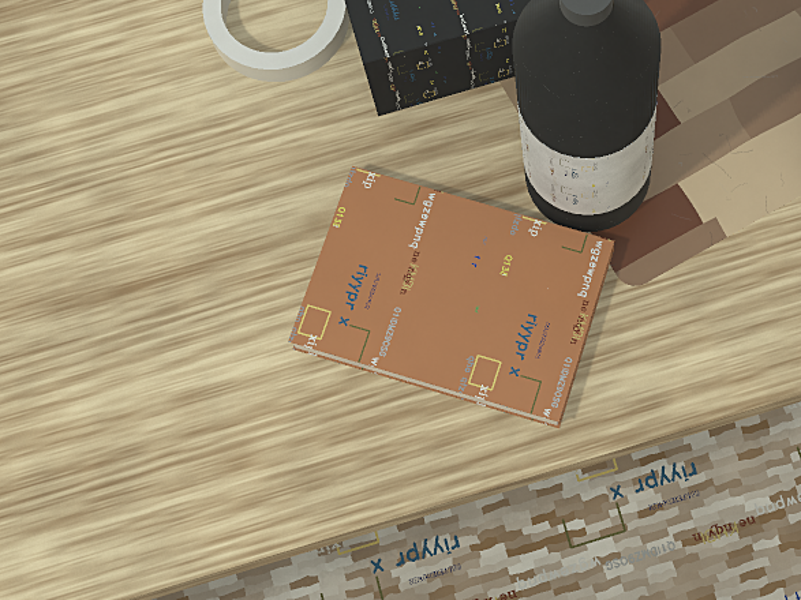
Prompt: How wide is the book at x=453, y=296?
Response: About 0.13 metres

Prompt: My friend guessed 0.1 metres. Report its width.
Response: About 0.13 metres

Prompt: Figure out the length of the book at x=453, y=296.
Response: About 0.19 metres

